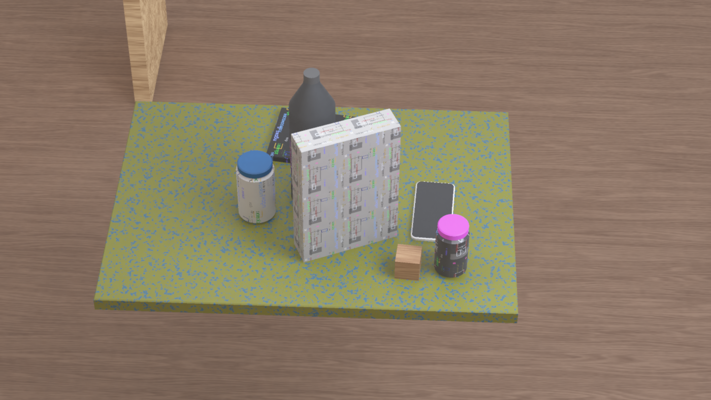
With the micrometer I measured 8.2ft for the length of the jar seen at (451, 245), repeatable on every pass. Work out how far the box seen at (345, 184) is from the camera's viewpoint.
roughly 9.4ft

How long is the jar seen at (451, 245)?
That 8.2ft doesn't fit this picture. I'd estimate 0.4ft.

